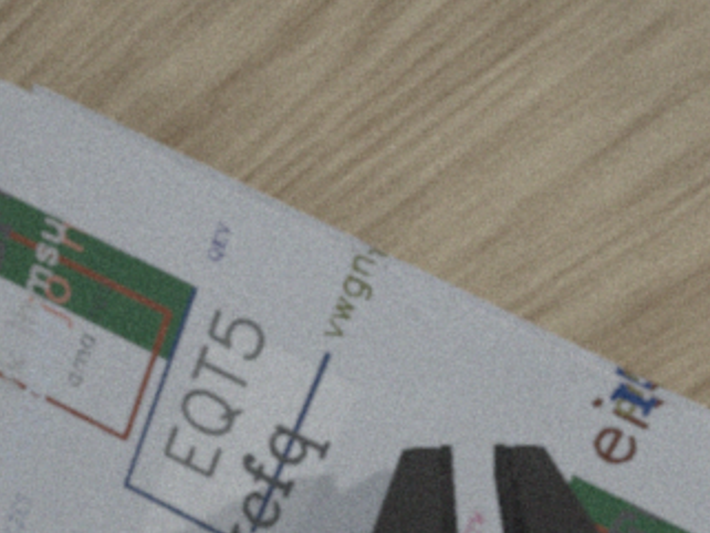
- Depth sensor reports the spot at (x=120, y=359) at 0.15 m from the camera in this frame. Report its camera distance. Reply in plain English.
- The distance between the lens and the spot at (x=120, y=359) is 0.15 m.
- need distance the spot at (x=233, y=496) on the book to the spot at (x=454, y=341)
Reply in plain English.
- The Euclidean distance from the spot at (x=233, y=496) on the book to the spot at (x=454, y=341) measures 0.053 m.
